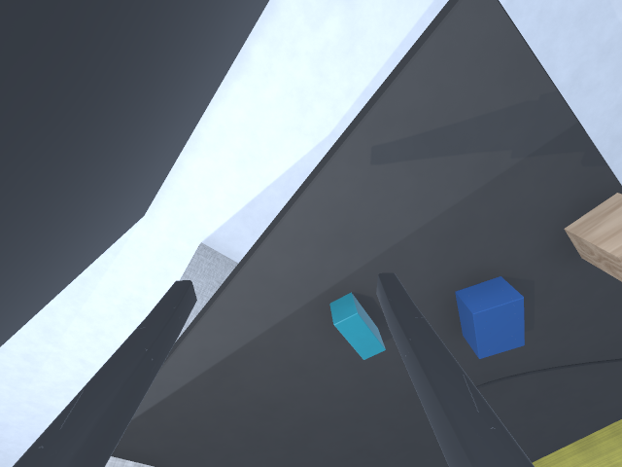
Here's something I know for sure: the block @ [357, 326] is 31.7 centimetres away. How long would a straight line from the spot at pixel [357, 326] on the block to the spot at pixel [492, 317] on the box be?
15.7 centimetres
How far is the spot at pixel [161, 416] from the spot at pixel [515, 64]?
62.2 centimetres
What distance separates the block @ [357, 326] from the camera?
31.7 centimetres
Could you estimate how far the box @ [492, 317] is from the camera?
32 centimetres
